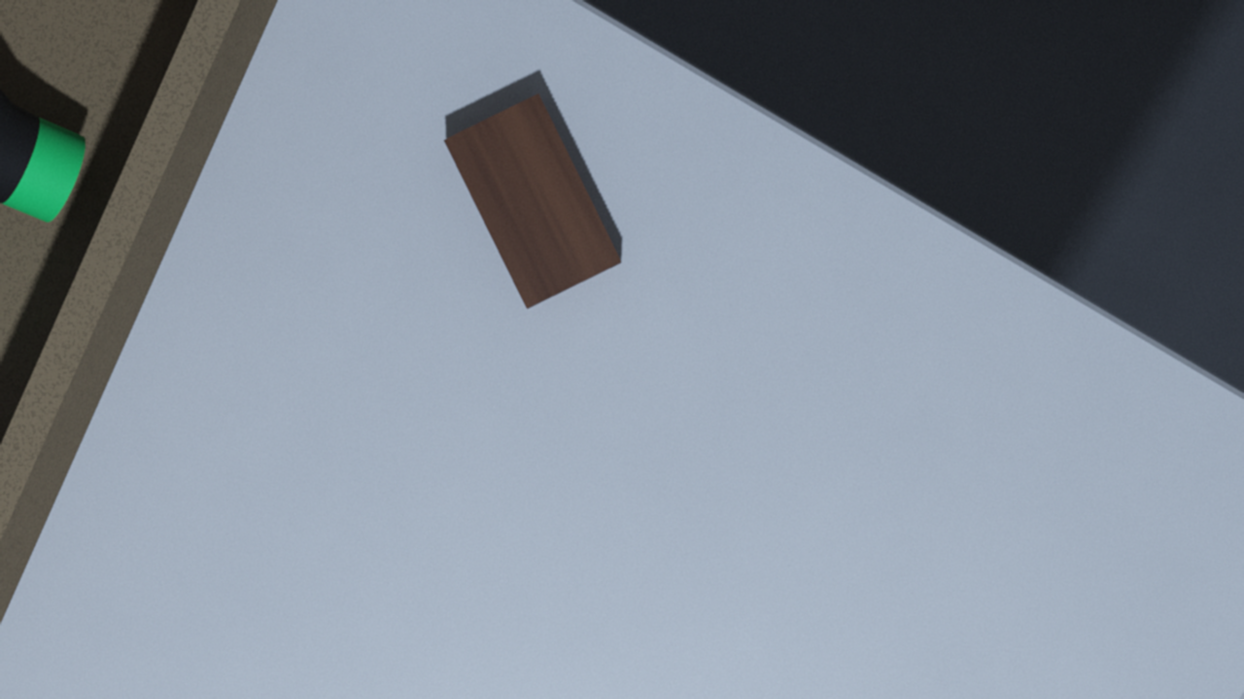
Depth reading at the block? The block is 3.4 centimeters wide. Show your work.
Physical size ≈ 3.4 cm (as stated)
Edges: (485, 224), (580, 178)
Size in pixels = √((580 - 485)² + (224 - 178)²) = 106 px
Focal length ≈ 3310 px
Distance = focal length × physical size / size in pixels = 3310 × 3.4 / 106 = 106.2 cm
